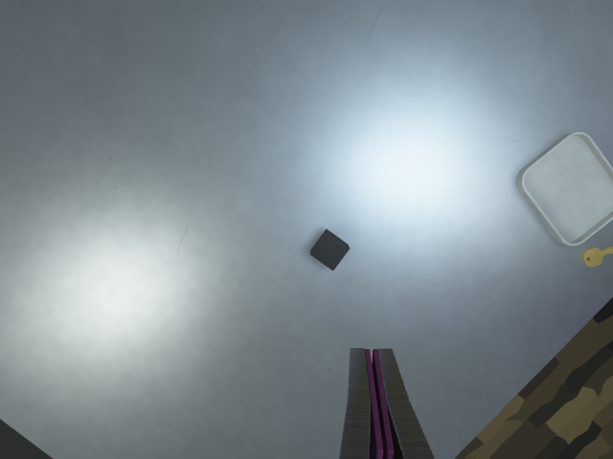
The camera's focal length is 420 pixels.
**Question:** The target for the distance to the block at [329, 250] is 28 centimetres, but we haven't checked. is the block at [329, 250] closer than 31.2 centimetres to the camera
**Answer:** No.

